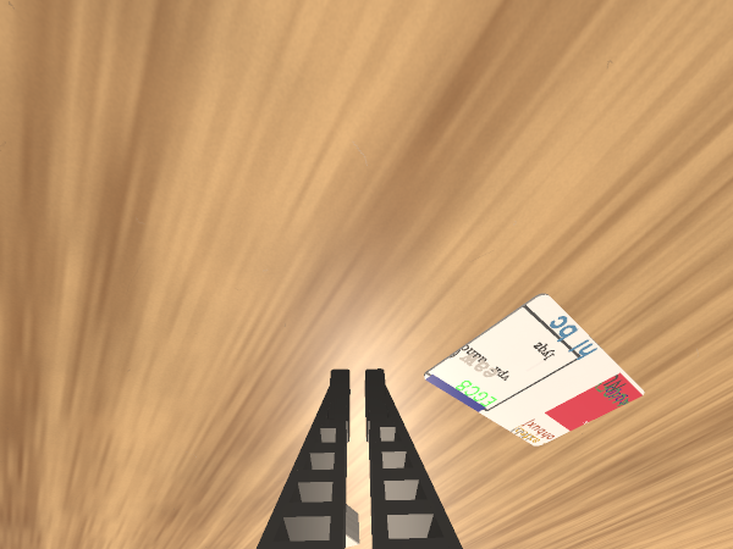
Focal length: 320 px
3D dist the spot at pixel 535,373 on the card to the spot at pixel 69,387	17.5 cm
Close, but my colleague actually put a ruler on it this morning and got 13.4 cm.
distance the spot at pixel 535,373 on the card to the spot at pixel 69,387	13.4 cm
